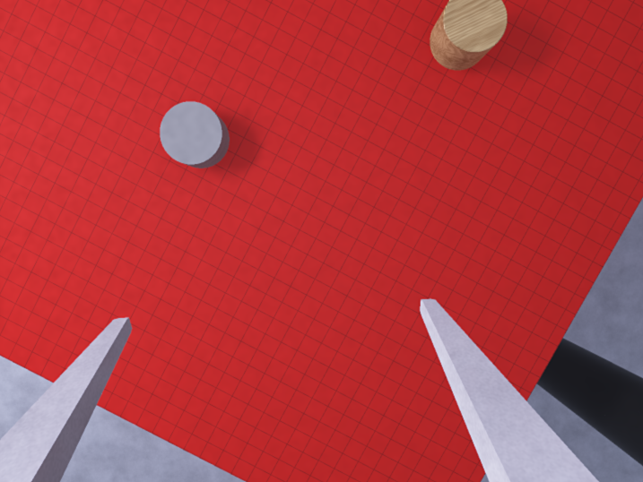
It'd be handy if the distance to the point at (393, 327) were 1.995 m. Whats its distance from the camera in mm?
412
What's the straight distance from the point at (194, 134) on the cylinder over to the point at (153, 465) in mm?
1022
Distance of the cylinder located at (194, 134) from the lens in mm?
374
